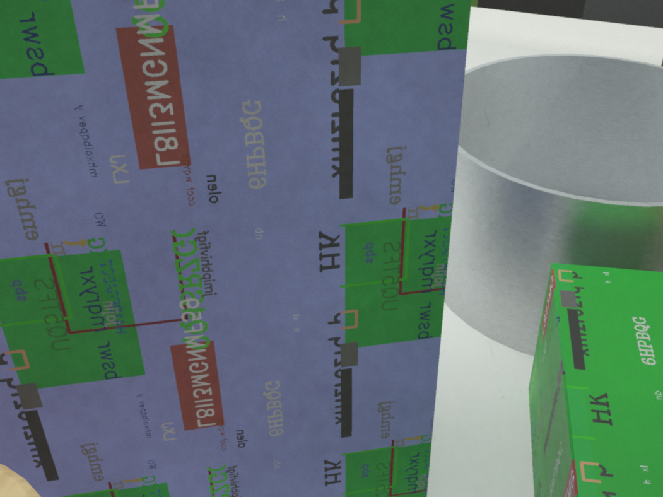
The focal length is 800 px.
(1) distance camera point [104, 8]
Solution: Approx. 189 mm.
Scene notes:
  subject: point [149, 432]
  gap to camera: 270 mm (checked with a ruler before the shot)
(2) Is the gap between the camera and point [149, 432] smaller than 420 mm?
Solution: Yes.
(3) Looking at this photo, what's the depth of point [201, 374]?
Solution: Approx. 259 mm.
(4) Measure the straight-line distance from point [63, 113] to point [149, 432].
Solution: Approx. 117 mm.
